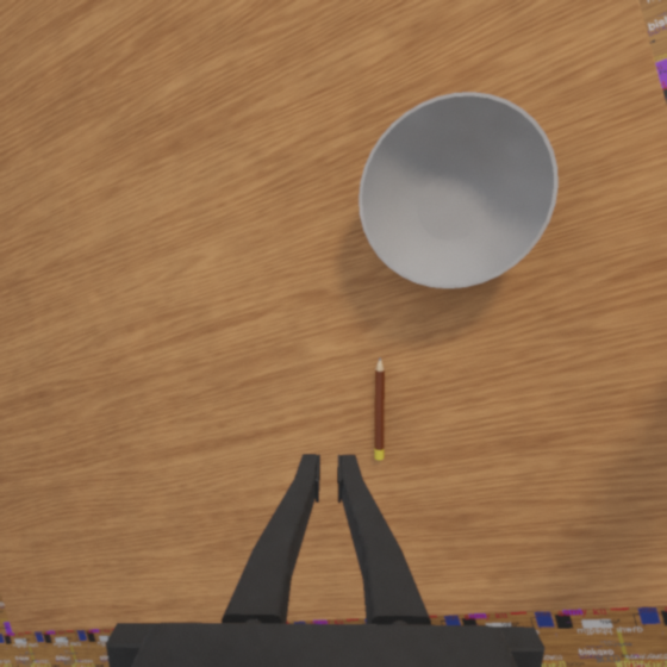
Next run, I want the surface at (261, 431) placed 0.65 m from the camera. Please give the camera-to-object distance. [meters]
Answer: 0.494
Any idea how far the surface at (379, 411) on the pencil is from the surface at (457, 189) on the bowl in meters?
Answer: 0.251
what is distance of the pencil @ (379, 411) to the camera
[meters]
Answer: 0.438
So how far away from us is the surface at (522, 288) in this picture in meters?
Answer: 0.395
